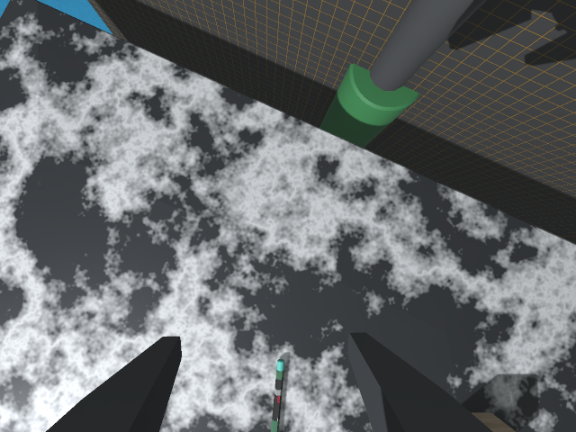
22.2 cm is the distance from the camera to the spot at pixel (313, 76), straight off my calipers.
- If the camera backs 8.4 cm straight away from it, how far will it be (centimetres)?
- 30.6 cm
